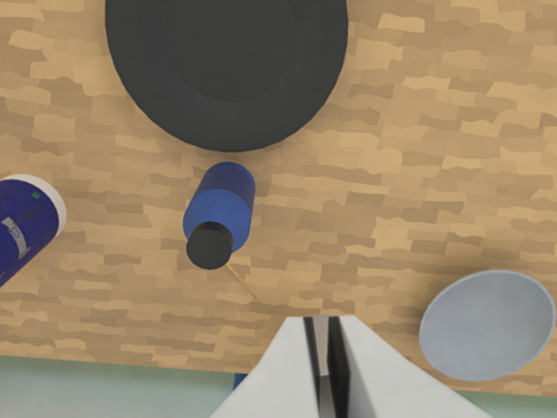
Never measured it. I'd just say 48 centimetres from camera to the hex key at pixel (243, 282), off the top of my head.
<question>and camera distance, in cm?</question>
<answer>43.4 centimetres</answer>
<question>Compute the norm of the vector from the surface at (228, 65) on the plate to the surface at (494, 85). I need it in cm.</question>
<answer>22.5 centimetres</answer>
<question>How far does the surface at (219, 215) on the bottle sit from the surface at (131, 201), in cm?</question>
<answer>14.4 centimetres</answer>
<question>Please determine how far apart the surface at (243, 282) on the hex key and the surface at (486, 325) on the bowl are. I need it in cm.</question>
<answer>26 centimetres</answer>
